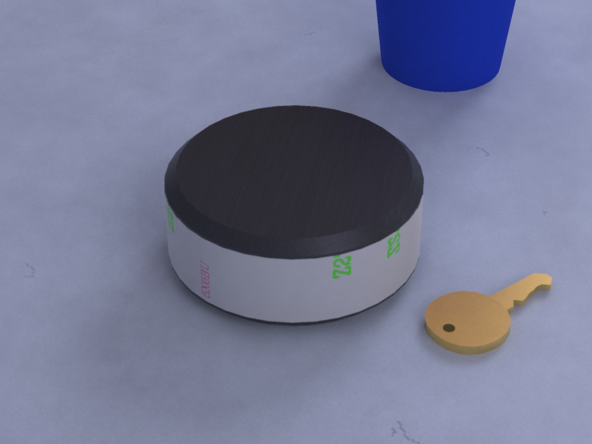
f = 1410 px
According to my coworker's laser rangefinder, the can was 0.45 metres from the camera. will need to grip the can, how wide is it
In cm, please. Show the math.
Distance from the camera ≈ 45.0 cm (your figure)
Edges: (166, 215), (421, 215)
Size in pixels = 421 - 166 = 255 px
True size = distance from the camera × size in pixels / focal length = 45.0 × 255 / 1410 = 8.1 cm
